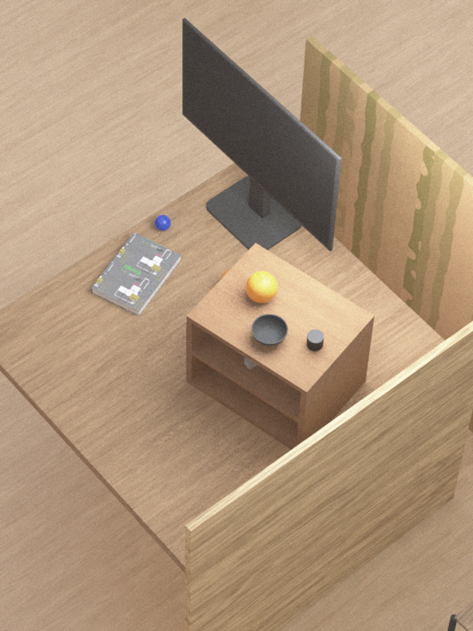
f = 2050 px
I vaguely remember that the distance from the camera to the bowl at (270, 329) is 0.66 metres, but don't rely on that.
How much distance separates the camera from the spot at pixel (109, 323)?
~5.16 metres
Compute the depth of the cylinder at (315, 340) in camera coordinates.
~4.76 metres
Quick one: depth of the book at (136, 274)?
~5.22 metres
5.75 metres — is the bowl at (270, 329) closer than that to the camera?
yes
